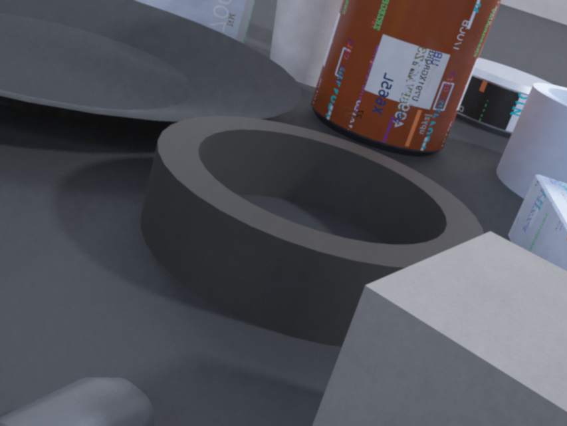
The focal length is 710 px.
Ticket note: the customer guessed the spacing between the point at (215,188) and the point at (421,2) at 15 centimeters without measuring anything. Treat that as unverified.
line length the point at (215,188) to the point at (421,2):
18 centimeters
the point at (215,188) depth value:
18 centimeters
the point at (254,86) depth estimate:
33.3 centimeters
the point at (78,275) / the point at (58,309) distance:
1.6 centimeters
